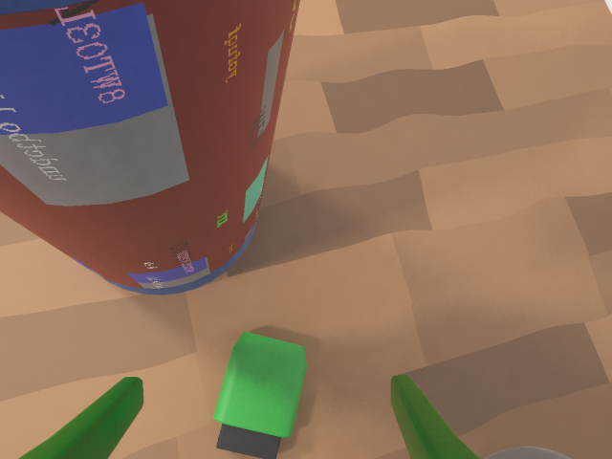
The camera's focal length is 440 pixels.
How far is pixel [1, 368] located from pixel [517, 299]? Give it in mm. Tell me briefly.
roughly 186 millimetres
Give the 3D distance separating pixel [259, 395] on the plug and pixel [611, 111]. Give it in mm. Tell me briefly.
Approximately 210 millimetres.
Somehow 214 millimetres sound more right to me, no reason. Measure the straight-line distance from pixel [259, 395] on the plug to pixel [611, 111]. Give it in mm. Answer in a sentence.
I'd say 210 millimetres.
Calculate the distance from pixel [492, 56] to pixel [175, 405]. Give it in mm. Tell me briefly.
About 205 millimetres.
